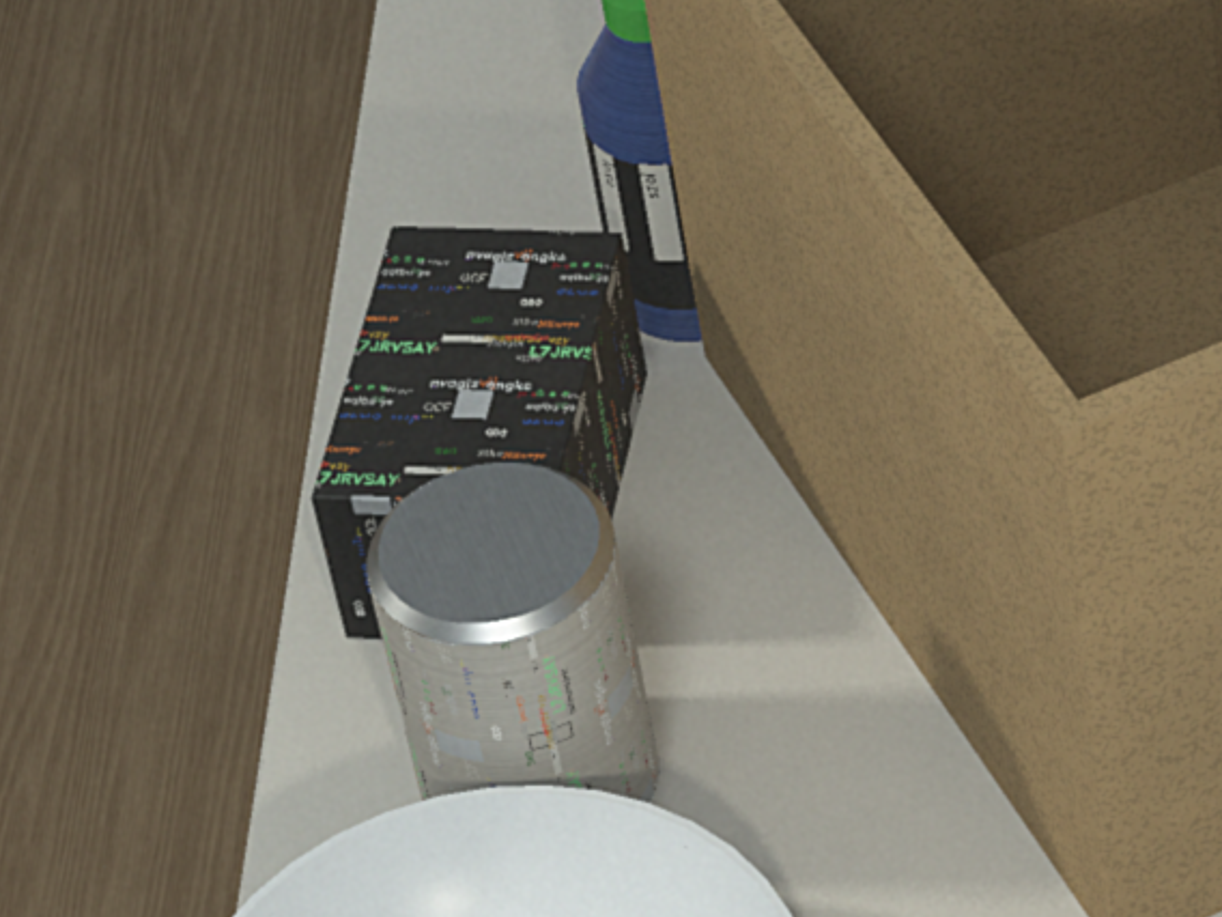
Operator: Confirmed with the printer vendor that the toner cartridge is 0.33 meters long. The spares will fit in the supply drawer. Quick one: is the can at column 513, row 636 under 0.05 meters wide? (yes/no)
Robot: no
